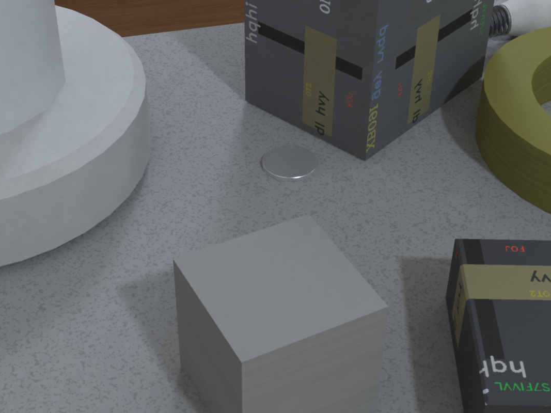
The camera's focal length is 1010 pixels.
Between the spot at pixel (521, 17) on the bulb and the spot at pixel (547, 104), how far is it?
about 5 centimeters
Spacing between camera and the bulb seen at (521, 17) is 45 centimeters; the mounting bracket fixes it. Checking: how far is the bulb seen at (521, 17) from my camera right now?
45 centimeters
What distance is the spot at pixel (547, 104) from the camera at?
about 42.3 centimeters
